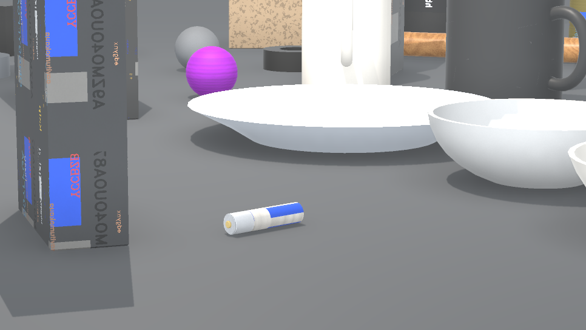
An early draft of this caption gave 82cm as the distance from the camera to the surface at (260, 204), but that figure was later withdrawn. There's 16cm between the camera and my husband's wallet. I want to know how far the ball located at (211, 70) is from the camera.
roughly 118.8cm
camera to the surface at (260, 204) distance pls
roughly 79.3cm
